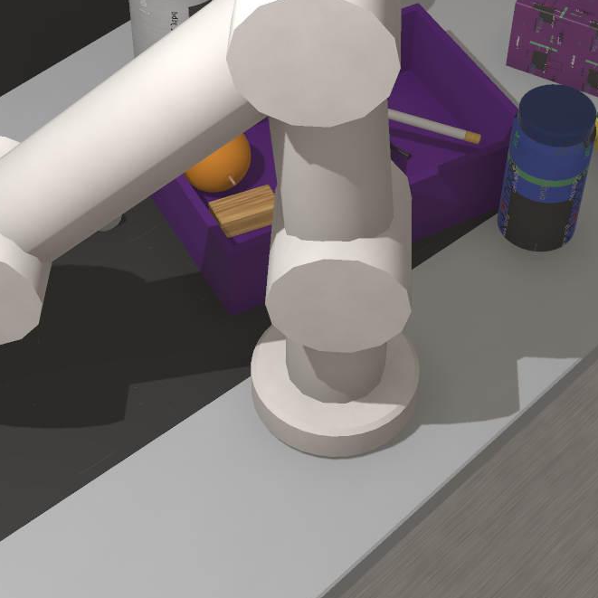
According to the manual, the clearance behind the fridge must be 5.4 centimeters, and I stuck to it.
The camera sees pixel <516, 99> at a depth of 140 centimeters.
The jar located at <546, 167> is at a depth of 119 centimeters.
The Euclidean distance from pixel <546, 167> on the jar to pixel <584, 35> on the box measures 23 centimeters.
